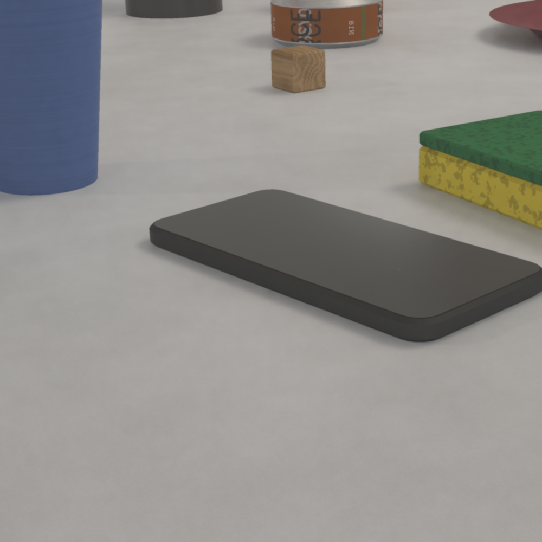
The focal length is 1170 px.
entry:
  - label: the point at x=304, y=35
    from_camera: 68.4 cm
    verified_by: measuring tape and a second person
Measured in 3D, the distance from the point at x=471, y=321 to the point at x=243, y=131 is 22.4 cm.
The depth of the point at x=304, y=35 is 68.4 cm.
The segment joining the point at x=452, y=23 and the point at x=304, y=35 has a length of 12.9 cm.
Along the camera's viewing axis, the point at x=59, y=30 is 40.1 cm out.
